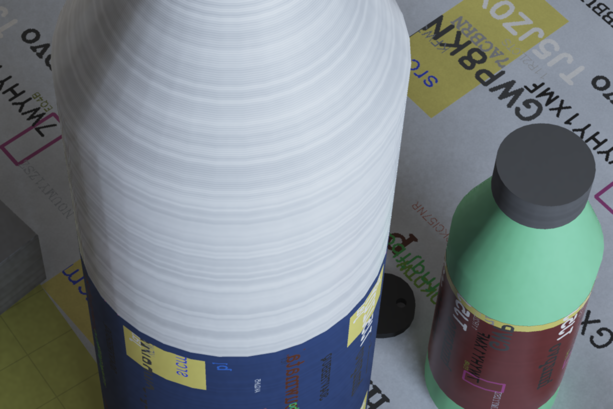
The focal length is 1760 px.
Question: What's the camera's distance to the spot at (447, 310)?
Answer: 23.1 inches

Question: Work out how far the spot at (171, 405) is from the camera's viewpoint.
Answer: 19.9 inches

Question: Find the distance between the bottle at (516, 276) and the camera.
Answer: 21.5 inches

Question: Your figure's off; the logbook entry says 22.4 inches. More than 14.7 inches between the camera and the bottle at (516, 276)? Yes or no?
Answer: yes

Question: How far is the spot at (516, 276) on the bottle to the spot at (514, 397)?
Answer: 3.1 inches

